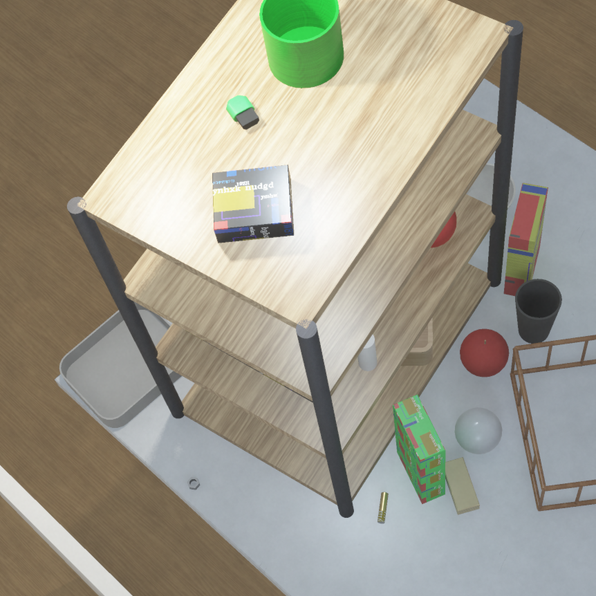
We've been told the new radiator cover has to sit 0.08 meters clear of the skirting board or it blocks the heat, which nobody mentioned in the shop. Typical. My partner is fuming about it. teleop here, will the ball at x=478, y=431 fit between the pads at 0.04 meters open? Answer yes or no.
No.
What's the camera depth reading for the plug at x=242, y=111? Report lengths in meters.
1.4
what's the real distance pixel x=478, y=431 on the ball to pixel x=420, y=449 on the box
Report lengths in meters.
0.16
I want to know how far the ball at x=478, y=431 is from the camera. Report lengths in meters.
1.79
